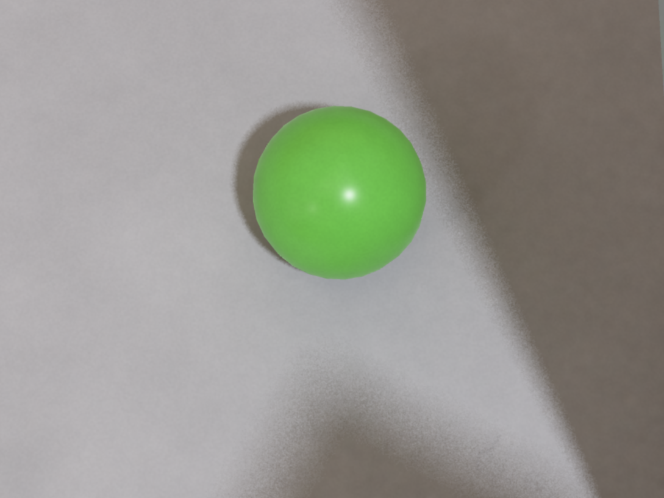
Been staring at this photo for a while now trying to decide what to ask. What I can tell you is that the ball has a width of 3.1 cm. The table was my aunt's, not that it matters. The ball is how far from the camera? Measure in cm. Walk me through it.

Real span = 3.1 cm (as stated)
Edge pixels: (253, 192), (425, 192)
Apparent span = 425 - 253 = 172 px
Focal length ~ 1710 px
Depth = focal length * real span / apparent span = 1710 * 3.1 / 172 = 30.8 cm
